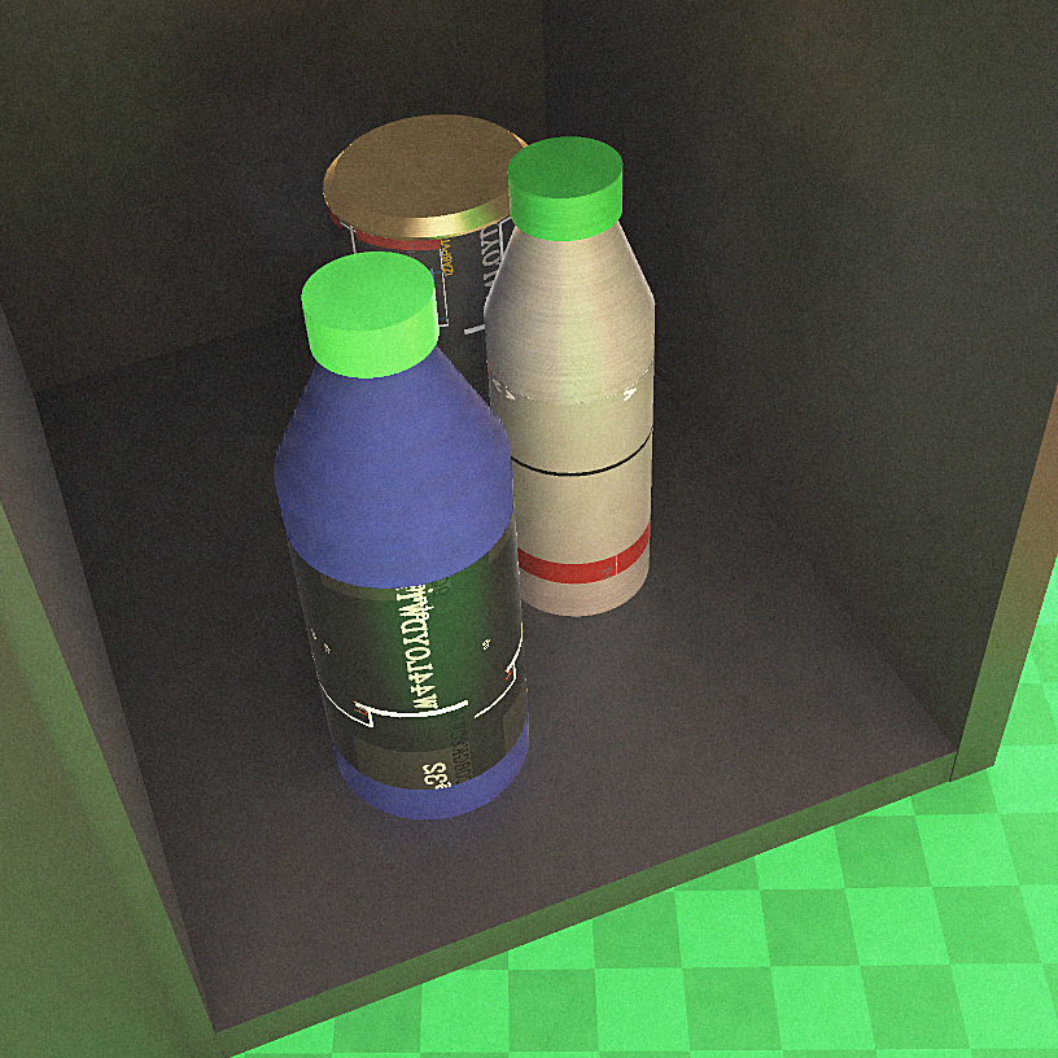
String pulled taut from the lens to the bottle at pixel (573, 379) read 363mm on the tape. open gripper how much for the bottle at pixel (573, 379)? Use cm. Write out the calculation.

Distance from the camera = 36.3 cm (from the question)
Endpoints: (488, 376), (652, 376)
Size in pixels = 652 - 488 = 164 px
Focal length ≈ 1490 px
Actual size = distance from the camera * size in pixels / focal length = 36.3 * 164 / 1490 = 4.0 cm
